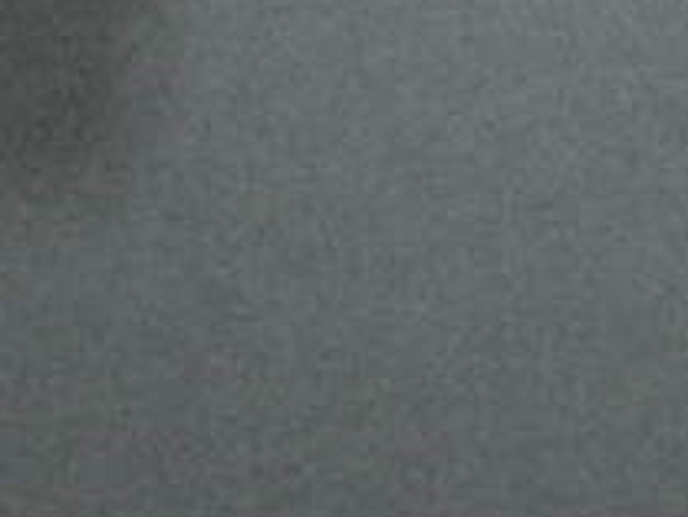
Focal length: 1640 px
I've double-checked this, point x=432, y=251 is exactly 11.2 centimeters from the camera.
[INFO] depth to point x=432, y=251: 11.2 centimeters
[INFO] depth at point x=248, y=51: 10.7 centimeters
